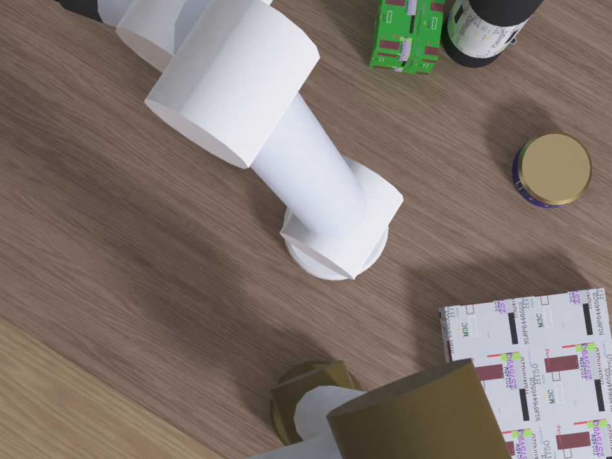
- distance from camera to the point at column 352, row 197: 89.7 cm
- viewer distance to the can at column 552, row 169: 108.3 cm
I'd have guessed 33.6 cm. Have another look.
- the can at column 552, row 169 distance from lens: 108.3 cm
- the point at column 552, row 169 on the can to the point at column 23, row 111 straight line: 61.1 cm
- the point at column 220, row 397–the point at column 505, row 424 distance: 31.7 cm
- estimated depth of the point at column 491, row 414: 48 cm
